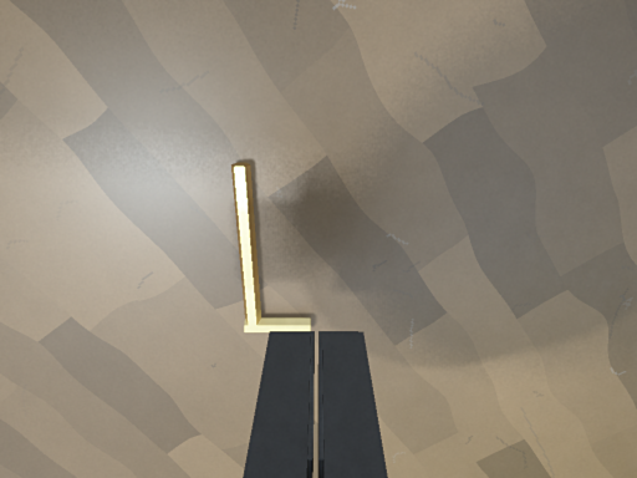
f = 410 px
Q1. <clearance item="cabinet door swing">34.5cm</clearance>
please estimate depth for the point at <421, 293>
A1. Approximately 11.8cm.

